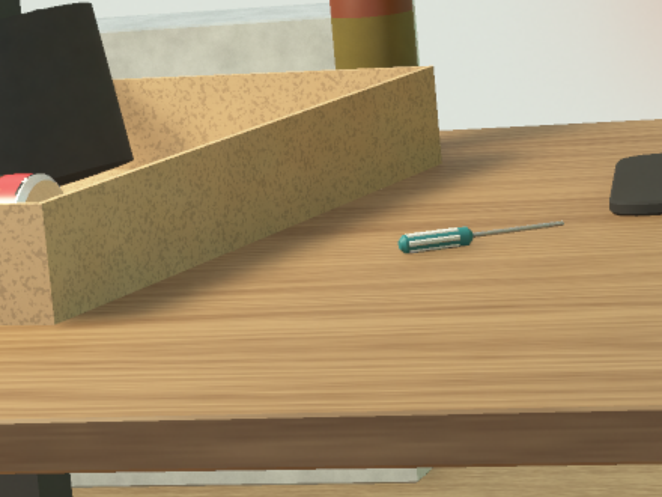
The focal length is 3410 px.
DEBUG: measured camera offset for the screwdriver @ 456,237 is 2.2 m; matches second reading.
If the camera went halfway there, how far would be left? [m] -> 1.1 m
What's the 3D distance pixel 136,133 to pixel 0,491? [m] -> 1.23 m
